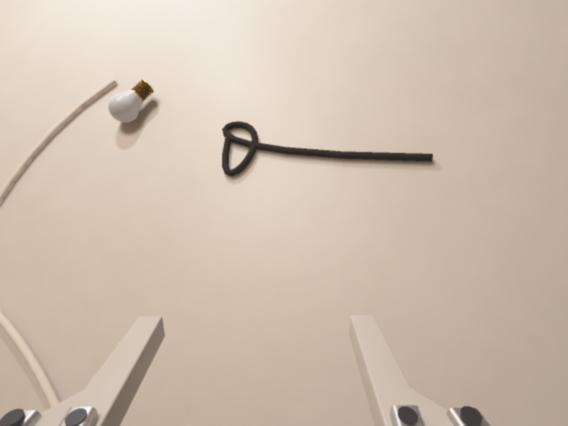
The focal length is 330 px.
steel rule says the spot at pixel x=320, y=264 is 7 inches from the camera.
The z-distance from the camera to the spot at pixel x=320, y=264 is 7 inches.
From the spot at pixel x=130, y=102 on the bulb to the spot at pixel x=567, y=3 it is 12 inches.
